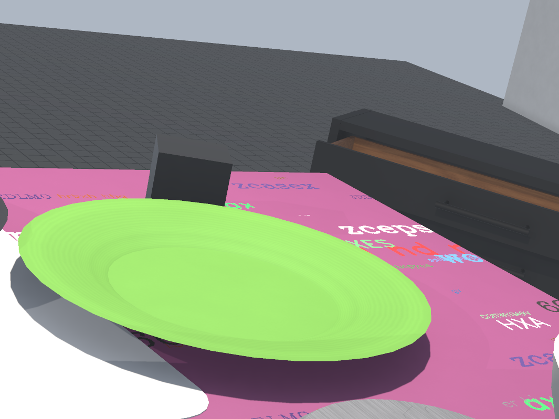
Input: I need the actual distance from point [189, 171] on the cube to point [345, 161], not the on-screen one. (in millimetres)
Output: About 1433 millimetres apart.
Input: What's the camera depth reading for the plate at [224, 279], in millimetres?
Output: Maybe 490 millimetres.
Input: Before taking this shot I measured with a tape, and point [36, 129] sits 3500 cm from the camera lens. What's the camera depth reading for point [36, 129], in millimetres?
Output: It looks closer to 3529 millimetres, so I'd double-check that 3500 cm.
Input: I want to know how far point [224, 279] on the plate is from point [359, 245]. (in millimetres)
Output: They're about 119 millimetres apart.
